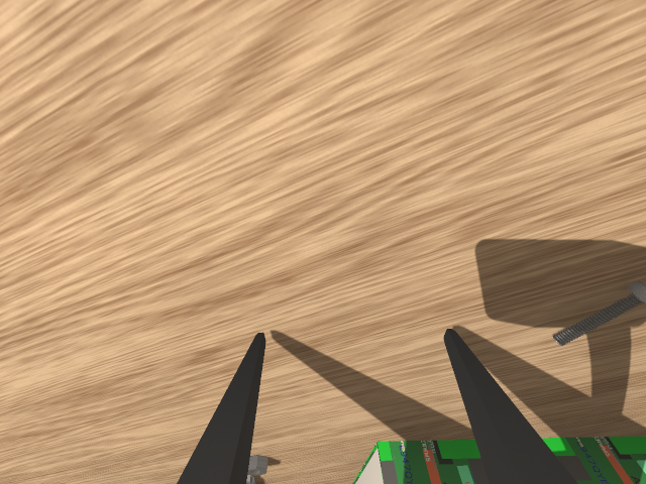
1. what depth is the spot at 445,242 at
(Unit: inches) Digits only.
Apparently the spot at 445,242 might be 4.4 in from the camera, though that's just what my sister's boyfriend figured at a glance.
3.7
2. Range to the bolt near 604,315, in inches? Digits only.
4.5
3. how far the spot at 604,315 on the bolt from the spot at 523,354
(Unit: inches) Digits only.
1.5
